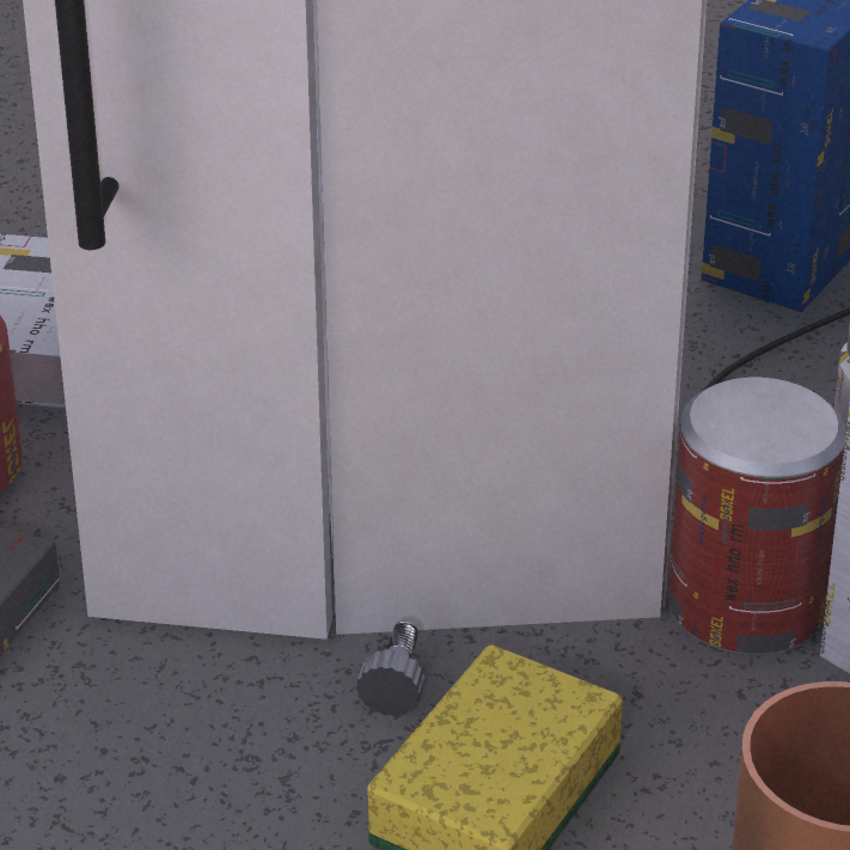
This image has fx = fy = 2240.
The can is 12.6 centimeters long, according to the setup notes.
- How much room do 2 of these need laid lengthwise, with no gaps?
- 25.2 centimeters
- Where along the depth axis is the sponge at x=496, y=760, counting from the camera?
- About 92.2 centimeters
